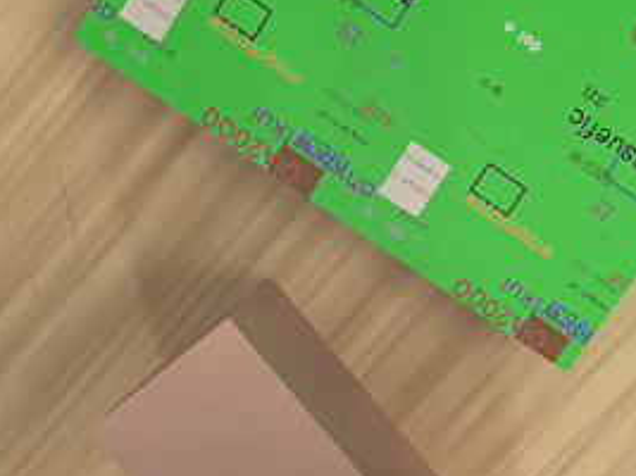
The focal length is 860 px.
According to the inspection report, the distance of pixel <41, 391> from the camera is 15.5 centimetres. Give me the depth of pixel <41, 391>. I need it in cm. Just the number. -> 15.5
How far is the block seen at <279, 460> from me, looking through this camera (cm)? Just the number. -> 11.4
